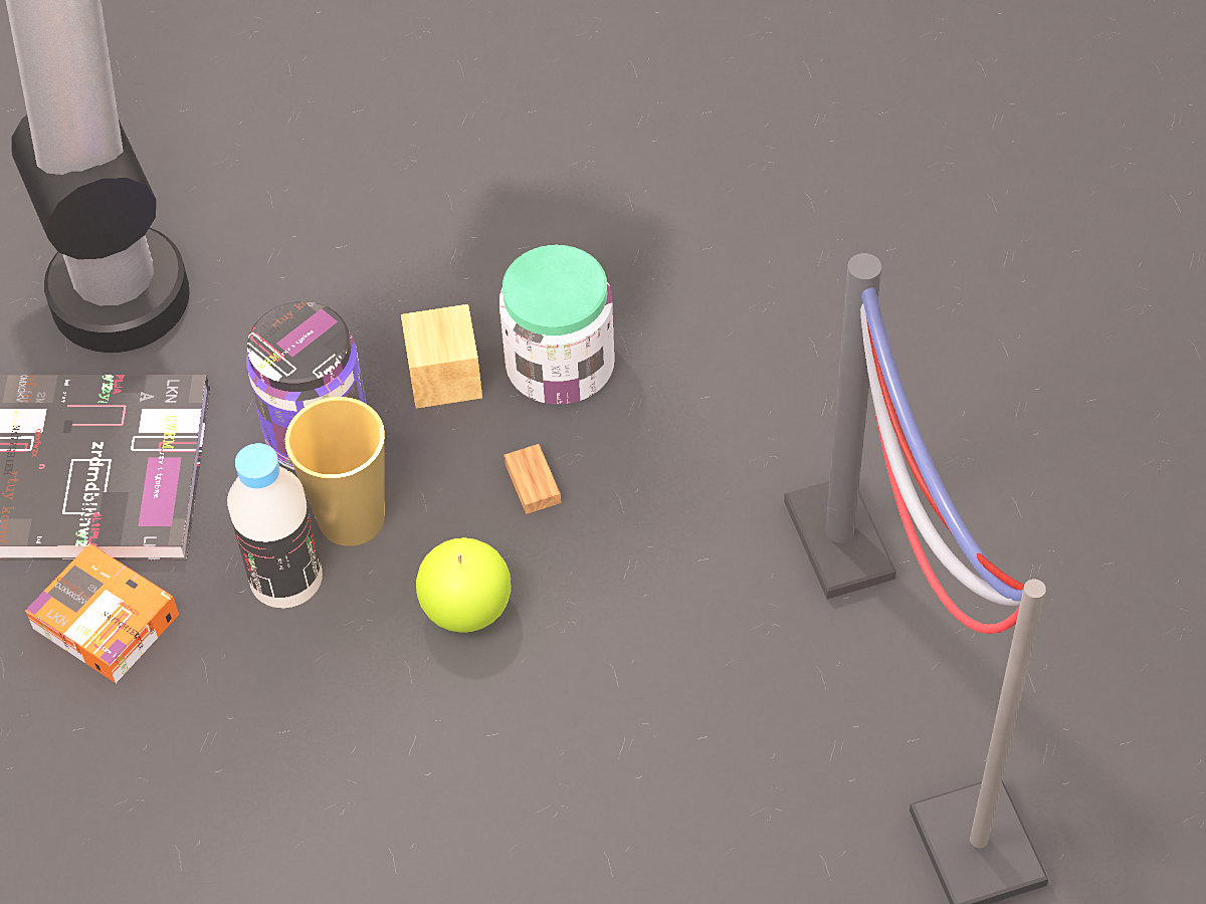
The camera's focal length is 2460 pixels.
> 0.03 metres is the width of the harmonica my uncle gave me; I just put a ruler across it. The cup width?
~0.07 metres
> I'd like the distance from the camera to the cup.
~1.87 metres
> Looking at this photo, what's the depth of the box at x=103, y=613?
~1.82 metres
